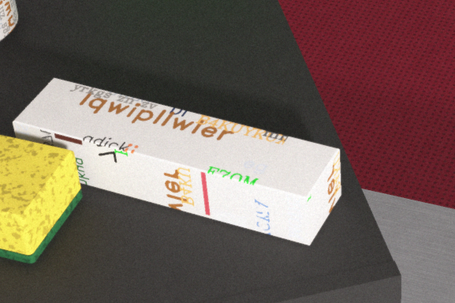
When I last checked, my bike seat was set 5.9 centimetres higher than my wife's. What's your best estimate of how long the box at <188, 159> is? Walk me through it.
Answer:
Depth ≈ 85.7 cm
Opposite edges: (15, 119), (337, 200)
Size in pixels = √((337 − 15)² + (200 − 119)²) = 332 px
Focal length ≈ 1420 px
Real size = depth × size in pixels ÷ focal length = 85.7 × 332 ÷ 1420 = 20.0 cm
